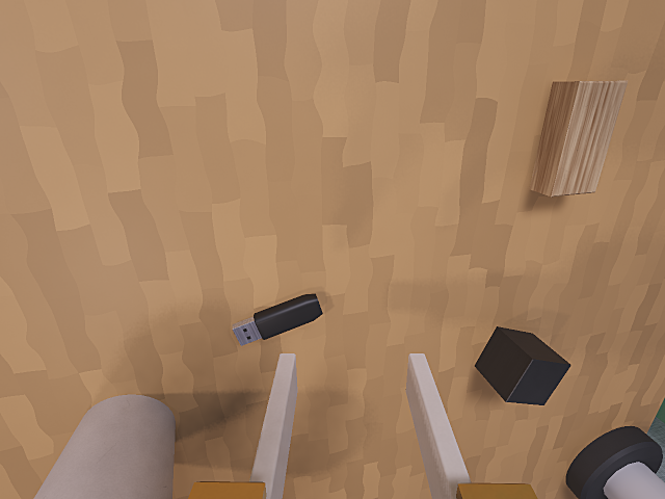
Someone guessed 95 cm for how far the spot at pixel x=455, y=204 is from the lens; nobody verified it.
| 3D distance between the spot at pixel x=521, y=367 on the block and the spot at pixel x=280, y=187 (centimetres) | 18 |
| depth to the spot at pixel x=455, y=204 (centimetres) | 19 |
